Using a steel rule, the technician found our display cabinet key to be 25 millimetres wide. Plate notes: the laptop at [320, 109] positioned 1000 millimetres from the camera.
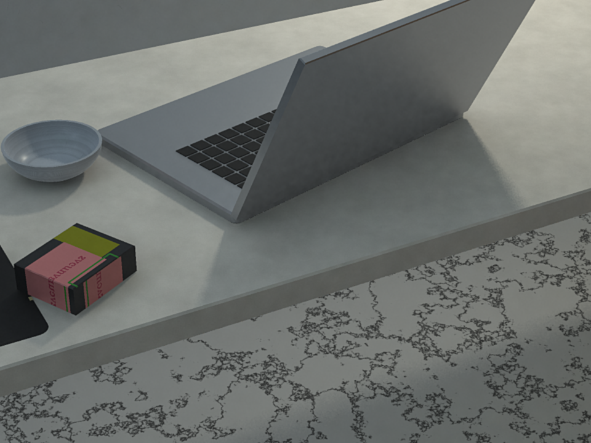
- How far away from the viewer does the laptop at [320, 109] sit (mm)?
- 1000 millimetres.
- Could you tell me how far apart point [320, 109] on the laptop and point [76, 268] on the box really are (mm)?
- 242 millimetres
